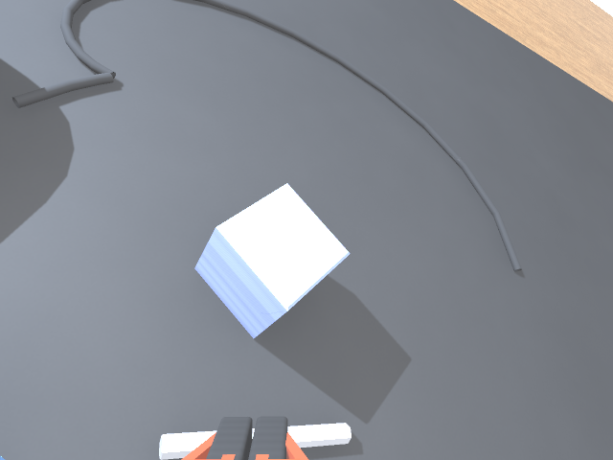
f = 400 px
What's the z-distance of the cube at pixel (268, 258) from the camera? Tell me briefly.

It's roughly 109 millimetres from the lens.

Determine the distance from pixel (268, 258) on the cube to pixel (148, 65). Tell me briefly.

Close to 105 millimetres.

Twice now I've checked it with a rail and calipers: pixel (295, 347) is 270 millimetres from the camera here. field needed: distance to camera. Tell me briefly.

You said it's 270 millimetres.

